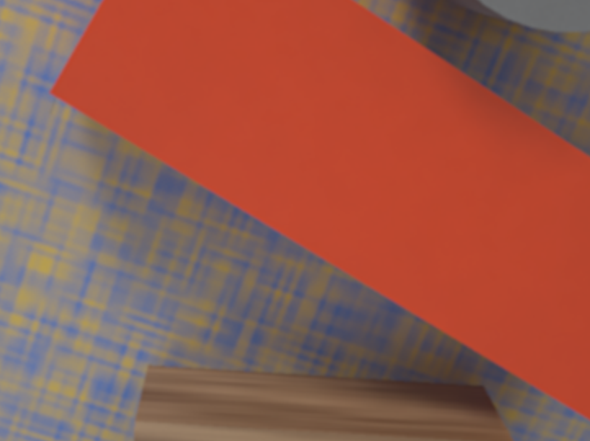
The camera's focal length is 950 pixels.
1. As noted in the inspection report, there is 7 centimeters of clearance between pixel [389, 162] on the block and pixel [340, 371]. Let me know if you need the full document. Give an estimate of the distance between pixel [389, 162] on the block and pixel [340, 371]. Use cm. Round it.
It comes to 7 centimeters.
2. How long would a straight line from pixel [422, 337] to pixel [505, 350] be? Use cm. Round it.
3 centimeters
